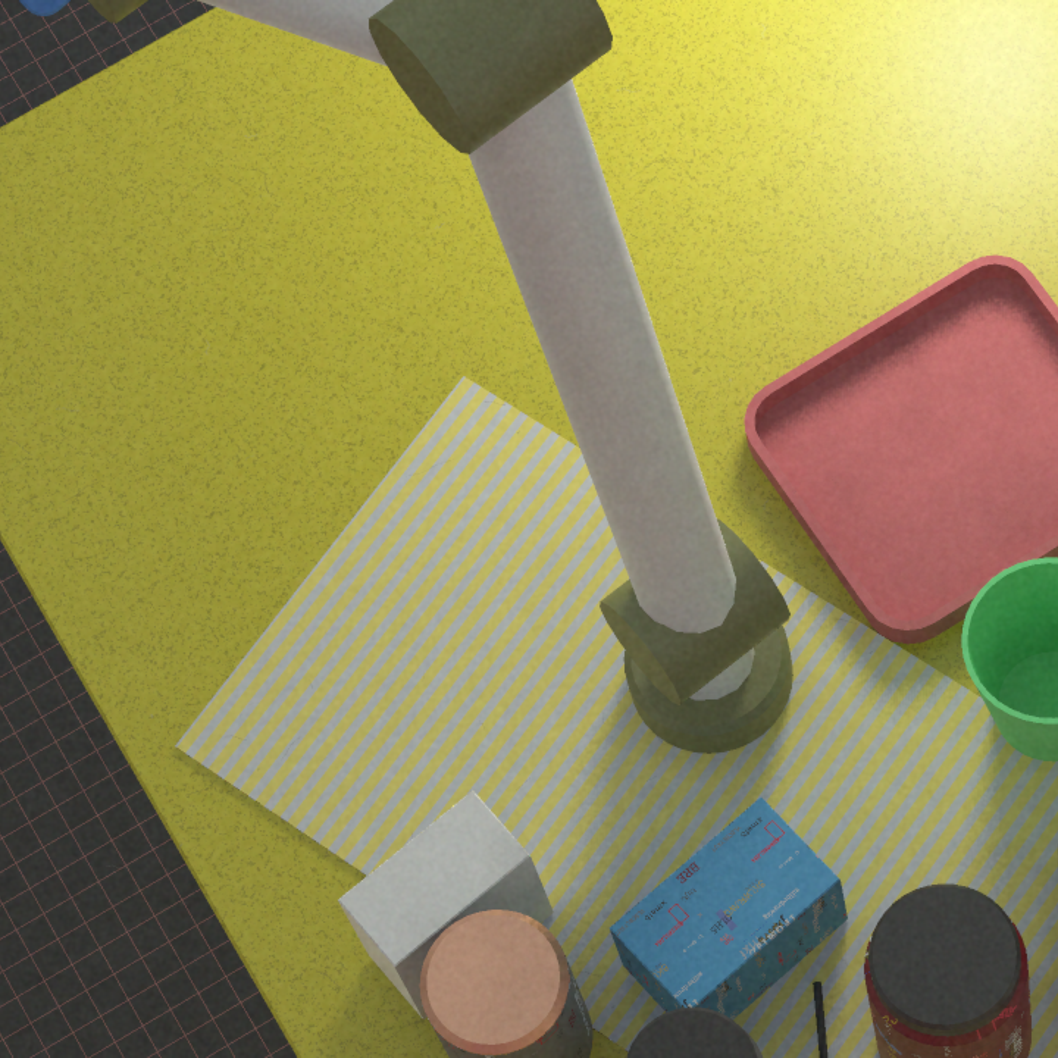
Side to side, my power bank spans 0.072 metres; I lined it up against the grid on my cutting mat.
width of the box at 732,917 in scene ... 0.11 metres
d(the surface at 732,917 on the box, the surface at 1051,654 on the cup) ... 0.24 metres
